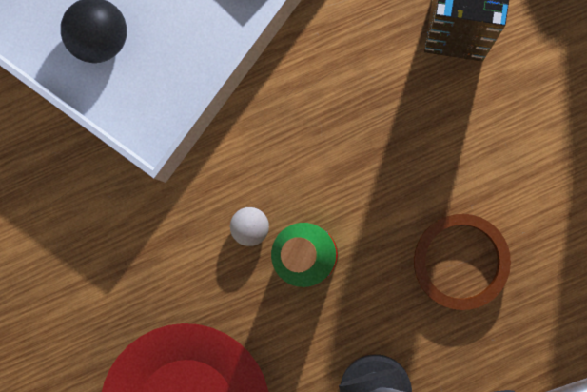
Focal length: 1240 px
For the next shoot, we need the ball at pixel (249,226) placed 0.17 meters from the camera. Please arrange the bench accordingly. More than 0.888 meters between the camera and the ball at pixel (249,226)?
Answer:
Yes.
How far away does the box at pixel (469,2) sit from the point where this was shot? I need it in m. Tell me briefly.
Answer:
The camera is 1.089 meters from the box at pixel (469,2).
